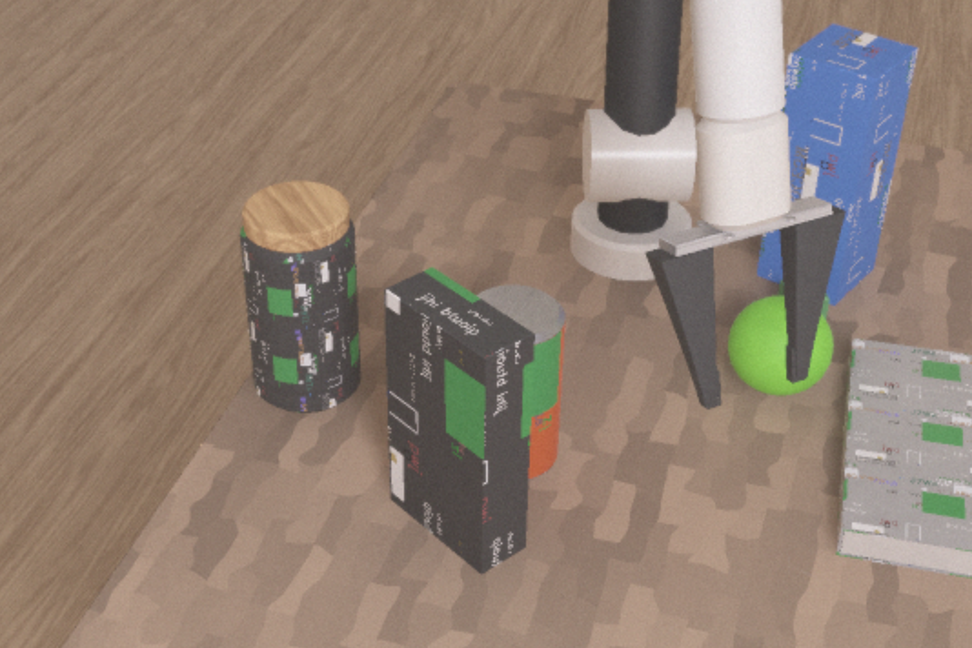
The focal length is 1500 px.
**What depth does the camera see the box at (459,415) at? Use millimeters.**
888

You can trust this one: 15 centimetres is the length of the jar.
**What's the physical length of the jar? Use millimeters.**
150

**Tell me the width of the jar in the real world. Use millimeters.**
68

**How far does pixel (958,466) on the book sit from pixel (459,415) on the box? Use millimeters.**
317

